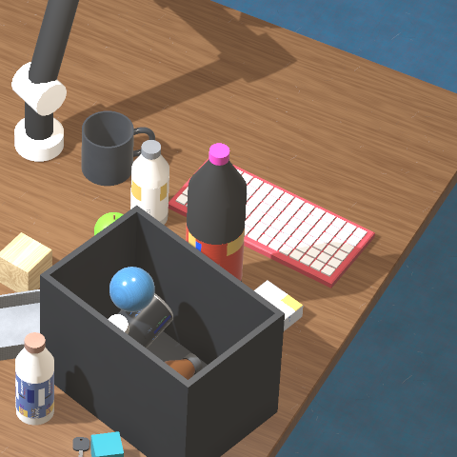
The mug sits 5.41 metres from the camera.
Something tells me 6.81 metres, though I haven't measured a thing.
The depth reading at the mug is 5.41 metres.
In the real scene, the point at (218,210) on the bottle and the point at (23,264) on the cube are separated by 0.34 metres, point to point.
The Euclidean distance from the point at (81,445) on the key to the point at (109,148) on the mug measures 0.54 metres.
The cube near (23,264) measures 0.07 metres across.
